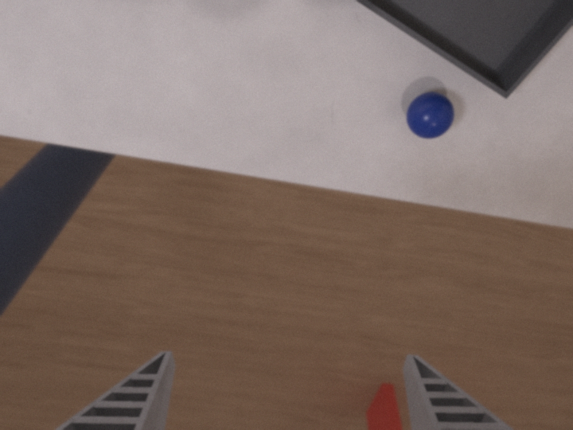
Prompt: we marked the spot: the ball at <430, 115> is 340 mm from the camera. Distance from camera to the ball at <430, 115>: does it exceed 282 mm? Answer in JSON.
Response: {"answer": true}

